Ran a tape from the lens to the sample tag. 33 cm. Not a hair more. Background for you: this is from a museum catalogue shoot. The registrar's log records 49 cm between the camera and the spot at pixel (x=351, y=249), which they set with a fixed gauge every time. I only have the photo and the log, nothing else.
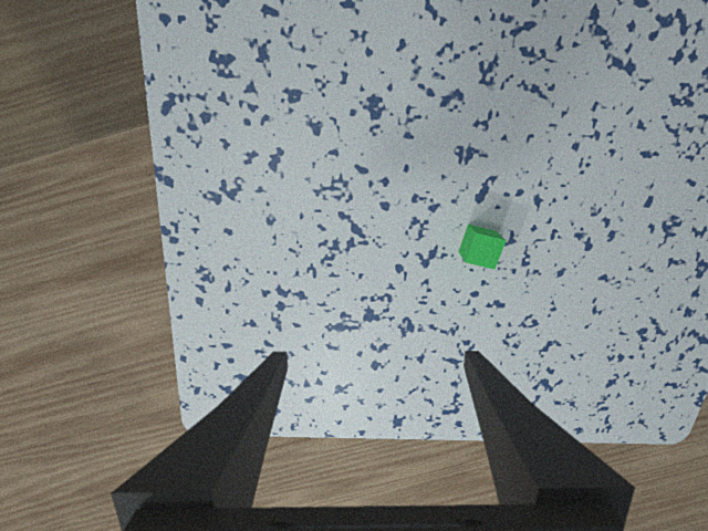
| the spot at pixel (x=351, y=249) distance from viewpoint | 49 cm |
